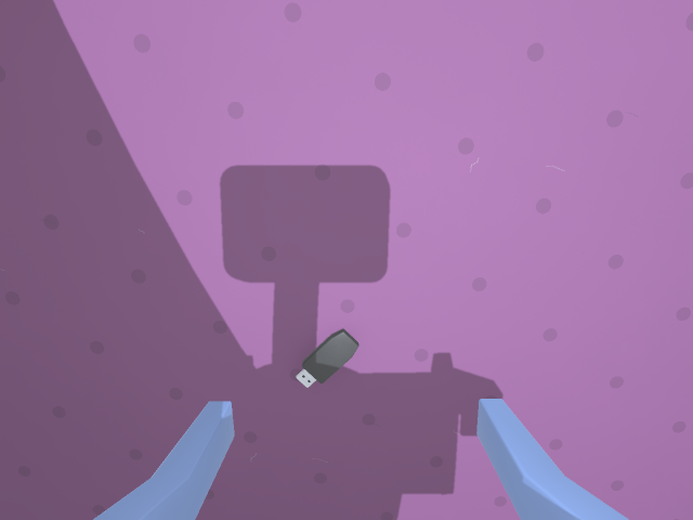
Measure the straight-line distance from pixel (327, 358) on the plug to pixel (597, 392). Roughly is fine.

About 0.13m, straight-line.

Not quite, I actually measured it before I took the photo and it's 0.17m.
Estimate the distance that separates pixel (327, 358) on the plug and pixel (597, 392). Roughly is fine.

I'll go with the given 0.17m.

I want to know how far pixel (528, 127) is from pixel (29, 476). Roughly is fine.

0.38m

